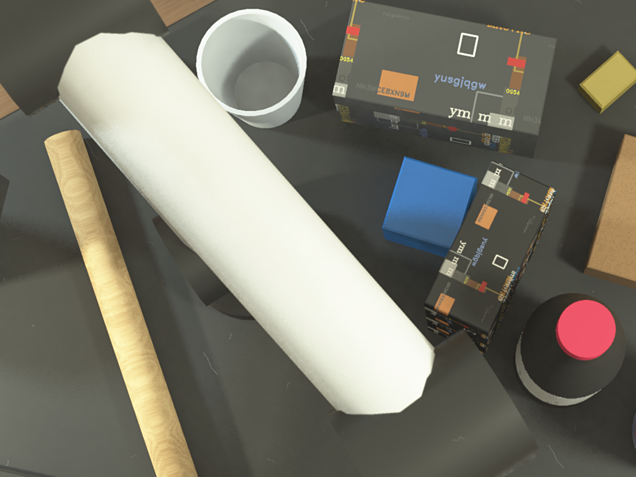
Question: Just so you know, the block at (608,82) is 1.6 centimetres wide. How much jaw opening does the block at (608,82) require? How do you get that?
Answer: Physical size ≈ 1.6 cm, as given
Answer: 1.6 cm
